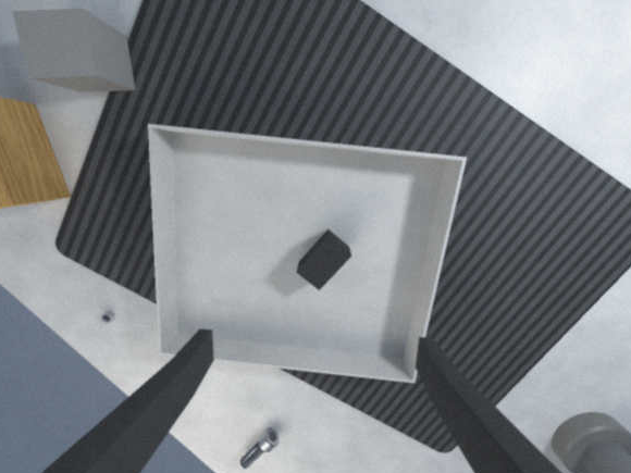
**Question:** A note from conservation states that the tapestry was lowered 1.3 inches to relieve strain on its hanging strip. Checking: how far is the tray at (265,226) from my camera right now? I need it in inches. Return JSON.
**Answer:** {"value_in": 12.5}

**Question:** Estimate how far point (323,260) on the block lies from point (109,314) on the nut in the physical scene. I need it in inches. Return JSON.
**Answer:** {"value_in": 11.1}

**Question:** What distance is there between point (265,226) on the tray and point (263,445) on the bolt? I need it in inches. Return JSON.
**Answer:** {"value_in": 11.6}

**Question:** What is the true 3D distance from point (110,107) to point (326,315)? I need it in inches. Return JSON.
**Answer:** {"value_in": 12.9}

